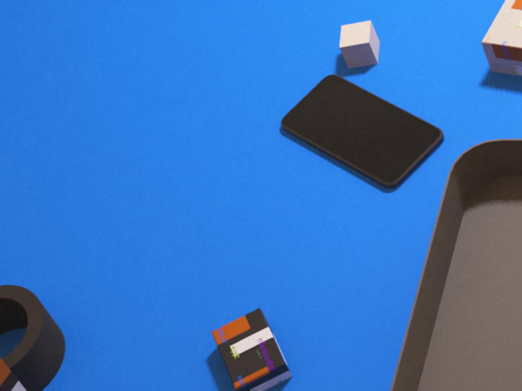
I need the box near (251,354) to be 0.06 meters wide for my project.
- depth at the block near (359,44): 1.75 meters
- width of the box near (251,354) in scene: 0.05 meters
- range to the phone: 1.71 meters
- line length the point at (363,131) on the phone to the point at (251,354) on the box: 0.27 meters
